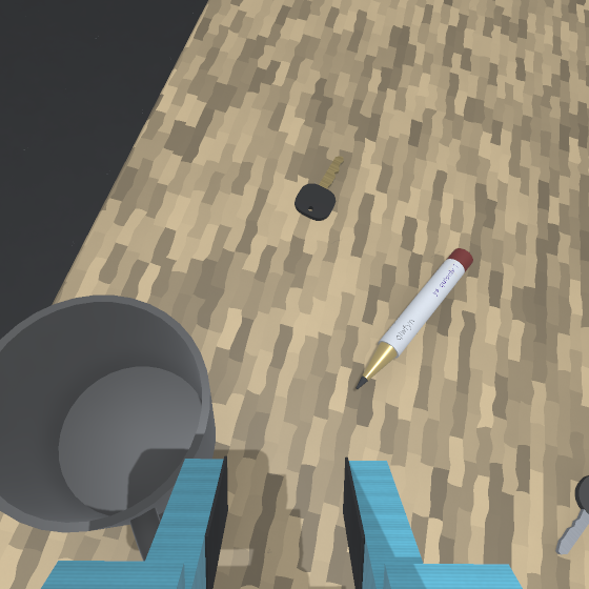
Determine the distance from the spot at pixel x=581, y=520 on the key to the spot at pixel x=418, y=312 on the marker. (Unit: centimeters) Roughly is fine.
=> Approximately 15 cm.
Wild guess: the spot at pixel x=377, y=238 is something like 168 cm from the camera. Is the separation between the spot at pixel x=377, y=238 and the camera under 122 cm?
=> Yes
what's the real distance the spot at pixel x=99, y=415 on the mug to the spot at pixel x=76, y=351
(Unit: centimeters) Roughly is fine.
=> Estimated: 5 cm.
